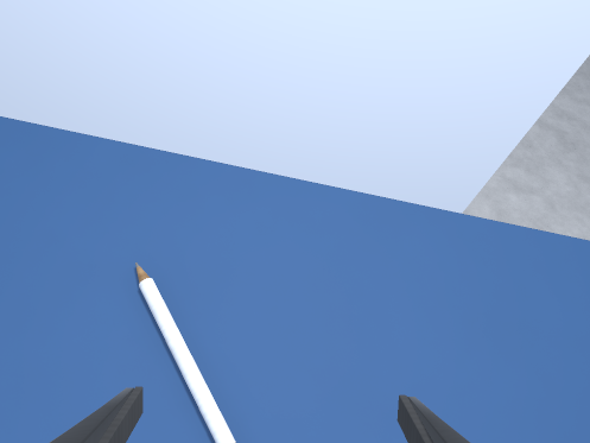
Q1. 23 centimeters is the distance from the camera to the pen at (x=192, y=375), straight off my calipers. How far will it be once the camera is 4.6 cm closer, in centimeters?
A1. 18.4 cm.

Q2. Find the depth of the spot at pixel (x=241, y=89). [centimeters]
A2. Around 66.5 cm.

